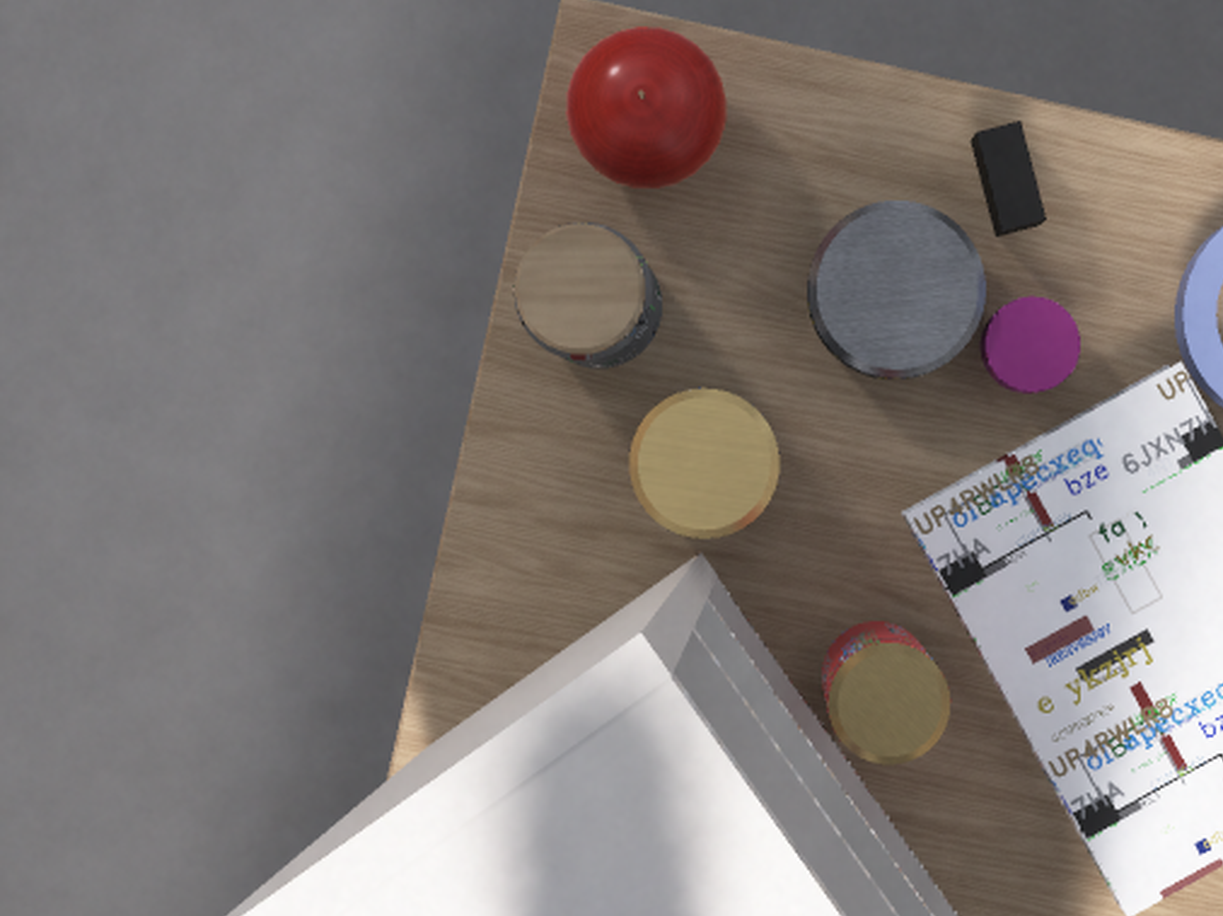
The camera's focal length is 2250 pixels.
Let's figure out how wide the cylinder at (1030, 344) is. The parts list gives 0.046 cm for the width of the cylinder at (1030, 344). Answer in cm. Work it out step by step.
0.046 cm can't be right, so I'll go by the picture.
Depth ~ 108.1 cm
Endpoints: (982, 345), (1079, 345)
Size in the image = 1079 - 982 = 97 px
Physical size = depth * size in the image / focal length = 108.1 * 97 / 2250 = 4.7 cm
